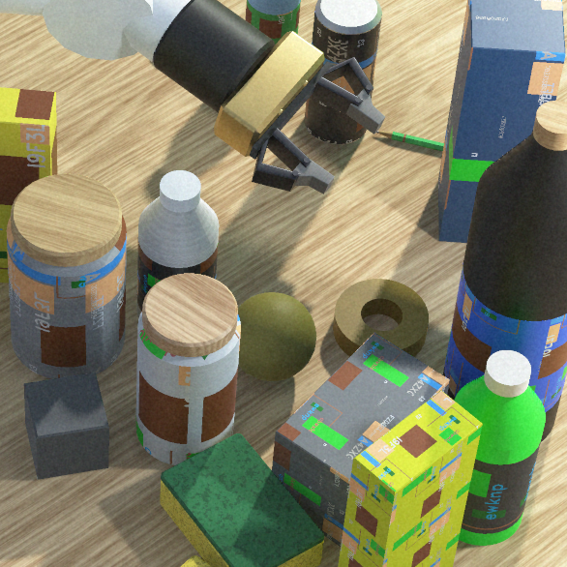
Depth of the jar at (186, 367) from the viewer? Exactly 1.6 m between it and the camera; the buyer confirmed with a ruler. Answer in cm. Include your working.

Depth ≈ 160.0 cm (your figure)
There's nothing to calculate: the depth is 160.0 cm.
